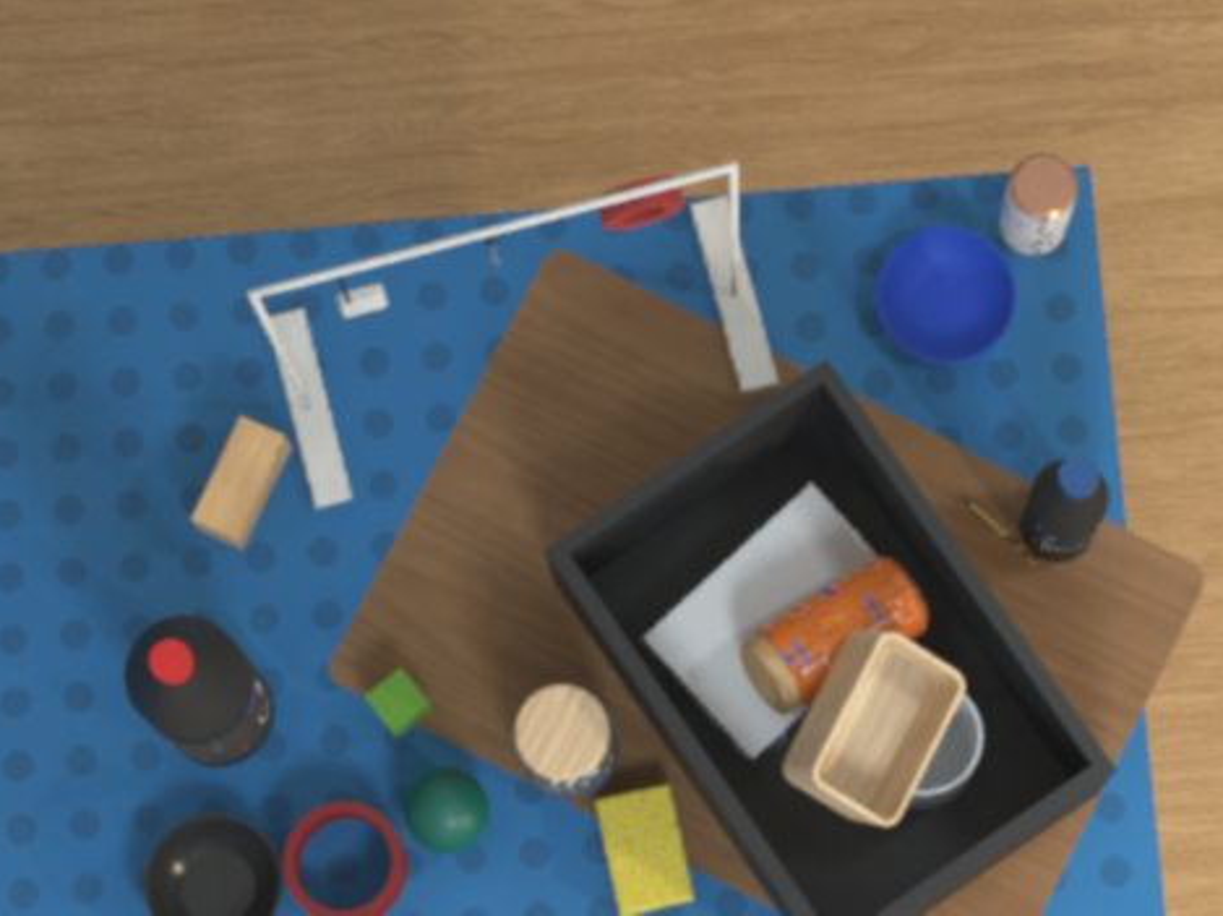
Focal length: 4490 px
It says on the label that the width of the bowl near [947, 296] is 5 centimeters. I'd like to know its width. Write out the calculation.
Real size ~ 5.0 cm (given)
There's nothing to calculate: the width is 5.0 cm.
